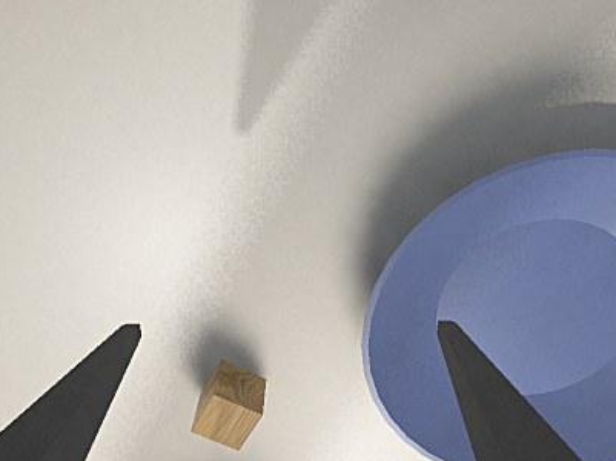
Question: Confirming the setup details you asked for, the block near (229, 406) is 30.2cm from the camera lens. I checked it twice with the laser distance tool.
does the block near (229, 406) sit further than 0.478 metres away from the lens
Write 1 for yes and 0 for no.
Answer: 0

